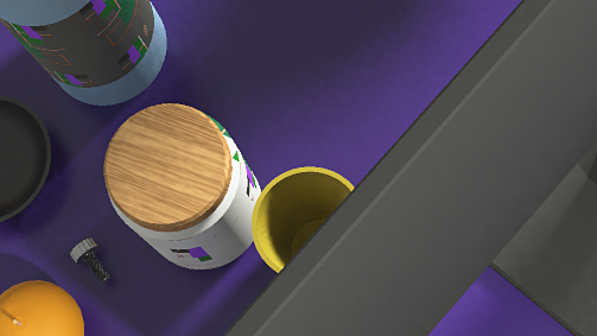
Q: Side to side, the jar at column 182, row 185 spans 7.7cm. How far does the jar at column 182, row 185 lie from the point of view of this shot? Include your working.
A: Physical size = 7.7 cm (from the question)
Opposite edges: (138, 232), (231, 139)
Size in pixels = √((231 - 138)² + (232 - 139)²) = 132 px
Focal length ≈ 1220 px
Depth = focal length × physical size / size in pixels = 1220 × 7.7 / 132 = 71.2 cm
